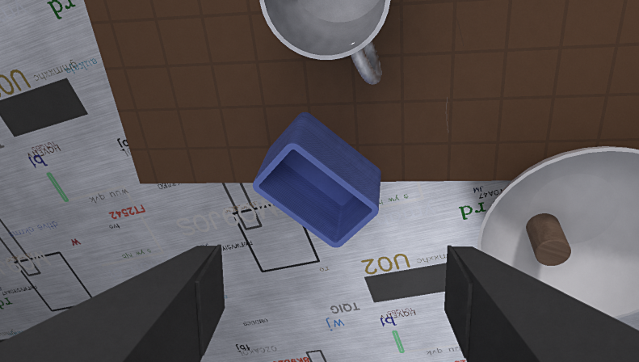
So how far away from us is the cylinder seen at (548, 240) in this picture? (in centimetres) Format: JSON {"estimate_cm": 45.3}
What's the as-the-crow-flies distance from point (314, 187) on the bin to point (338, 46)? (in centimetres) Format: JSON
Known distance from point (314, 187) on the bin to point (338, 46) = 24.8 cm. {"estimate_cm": 24.8}
